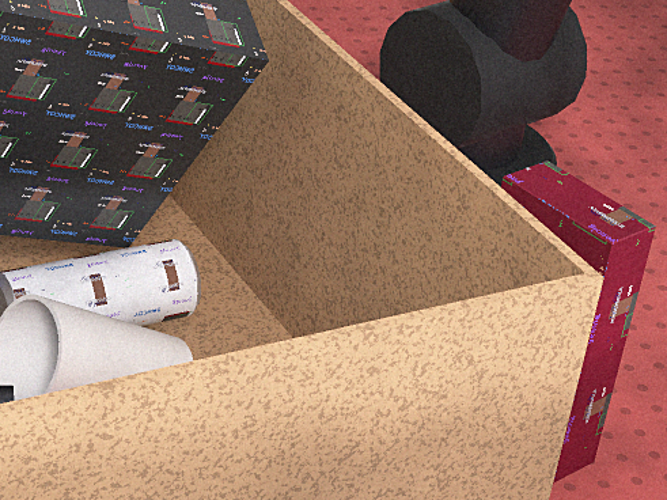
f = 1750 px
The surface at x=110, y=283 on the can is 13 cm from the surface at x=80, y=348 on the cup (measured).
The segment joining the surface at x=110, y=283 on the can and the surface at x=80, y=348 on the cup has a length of 13 cm.
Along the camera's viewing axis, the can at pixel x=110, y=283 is 111.8 cm out.
